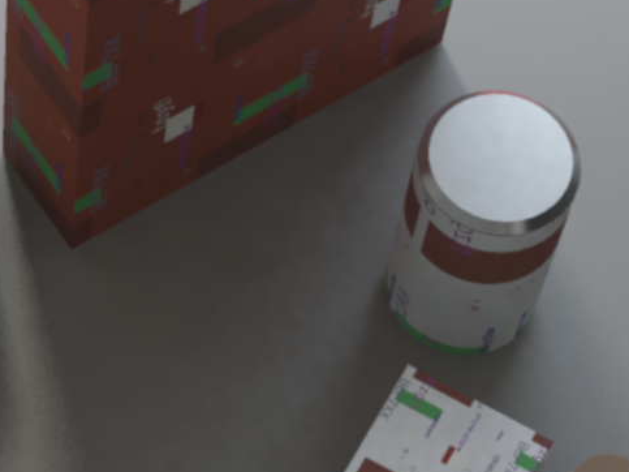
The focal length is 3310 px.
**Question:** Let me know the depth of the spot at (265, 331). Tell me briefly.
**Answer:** Looks like 142 centimetres.

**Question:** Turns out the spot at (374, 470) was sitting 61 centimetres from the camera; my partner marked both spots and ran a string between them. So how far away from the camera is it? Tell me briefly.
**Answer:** 61 centimetres, going by the figure you gave.

